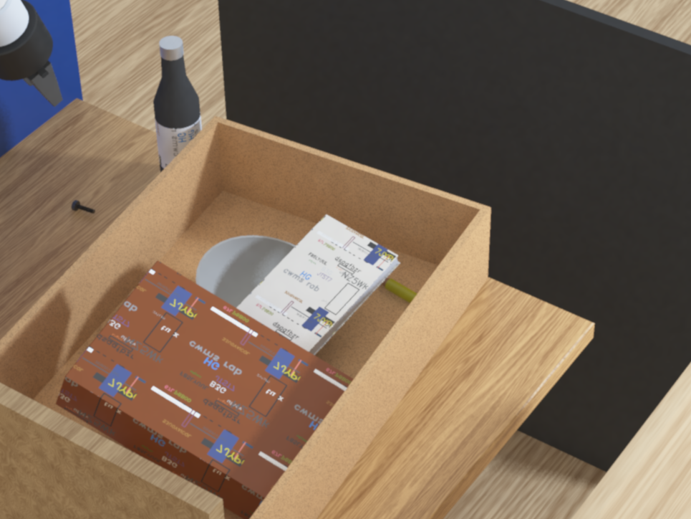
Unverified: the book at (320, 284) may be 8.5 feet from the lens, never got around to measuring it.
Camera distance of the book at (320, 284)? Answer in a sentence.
Relative to the camera, the book at (320, 284) sits at a depth of 7.7 feet.
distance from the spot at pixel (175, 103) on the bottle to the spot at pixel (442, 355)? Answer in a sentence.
The Euclidean distance from the spot at pixel (175, 103) on the bottle to the spot at pixel (442, 355) measures 1.6 feet.
